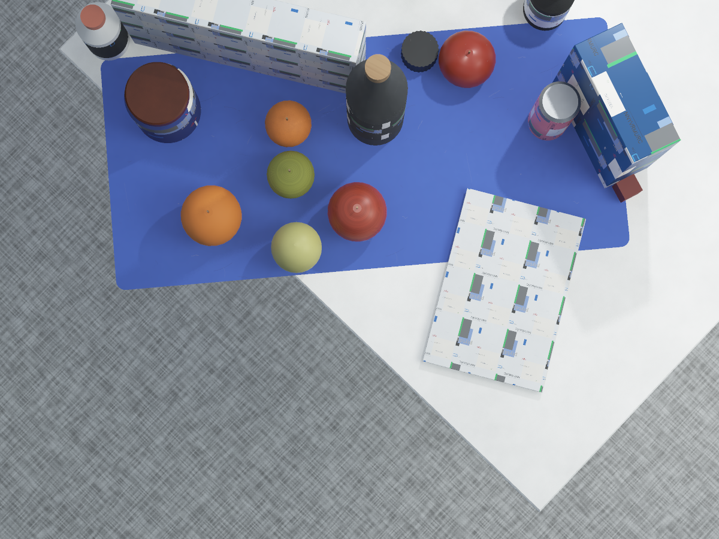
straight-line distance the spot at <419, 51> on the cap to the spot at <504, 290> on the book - 0.34 m.
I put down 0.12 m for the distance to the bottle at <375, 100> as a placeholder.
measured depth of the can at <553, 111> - 1.86 m.
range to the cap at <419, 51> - 1.97 m.
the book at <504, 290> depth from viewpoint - 1.96 m.
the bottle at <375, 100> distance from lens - 1.77 m.
